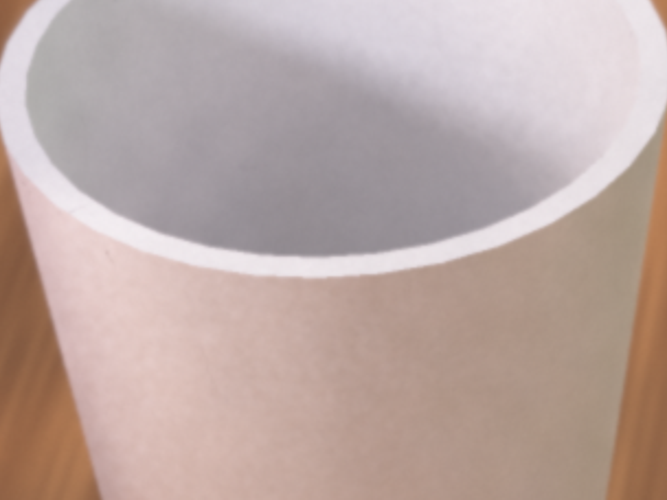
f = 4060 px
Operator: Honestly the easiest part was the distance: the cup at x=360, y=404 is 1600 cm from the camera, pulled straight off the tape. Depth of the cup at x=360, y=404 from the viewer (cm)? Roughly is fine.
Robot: That 1600 cm doesn't fit this picture. I'd estimate 39 cm.
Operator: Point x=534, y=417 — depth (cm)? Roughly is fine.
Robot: 40 cm
